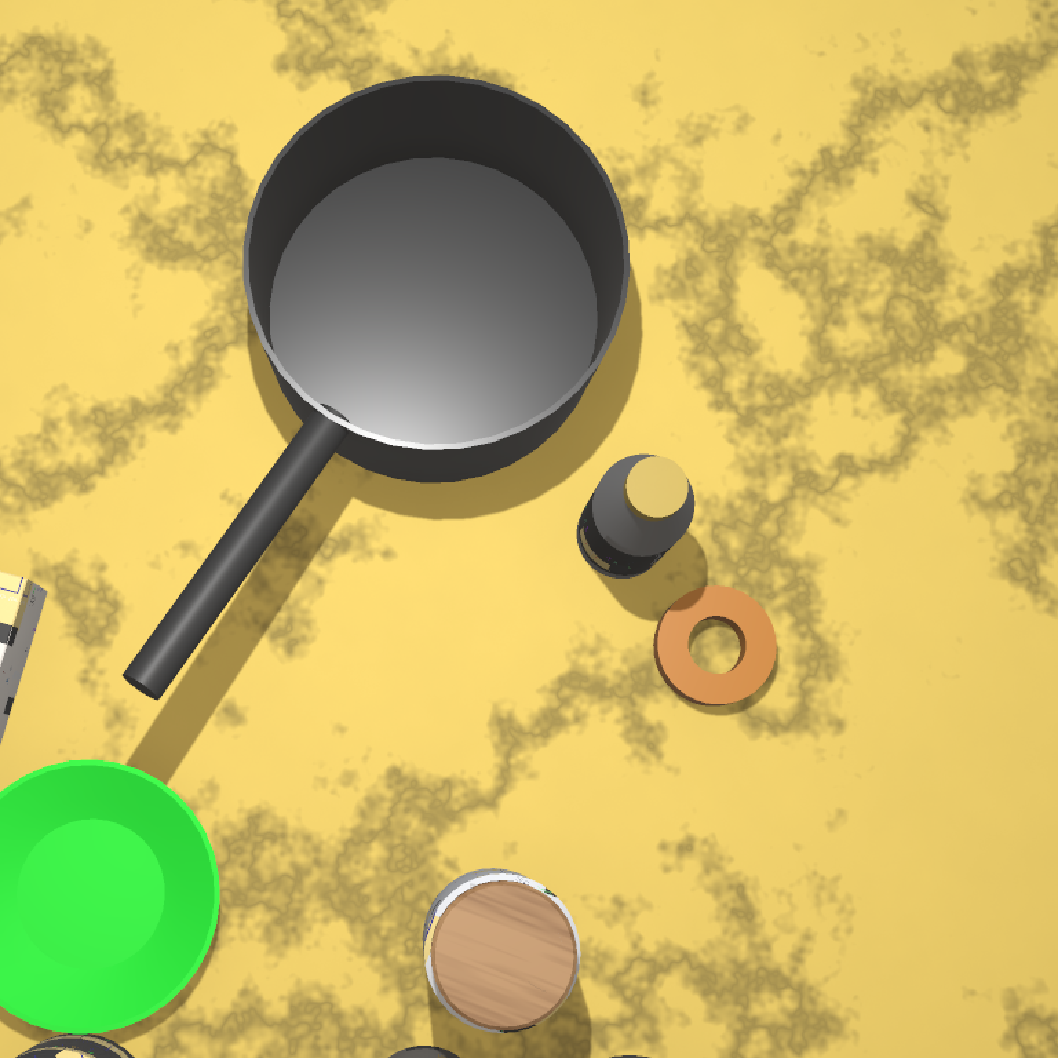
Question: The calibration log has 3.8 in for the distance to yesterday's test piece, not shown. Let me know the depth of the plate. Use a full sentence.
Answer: The plate is at a depth of 41.5 in.

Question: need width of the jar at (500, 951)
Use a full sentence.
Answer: The width across the jar at (500, 951) works out to 3 in.

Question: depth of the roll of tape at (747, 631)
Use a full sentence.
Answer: In camera coordinates, the roll of tape at (747, 631) has a depth of 41.8 in.

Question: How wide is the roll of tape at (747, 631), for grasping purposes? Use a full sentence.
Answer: In reality, the roll of tape at (747, 631) is 2.7 in wide.

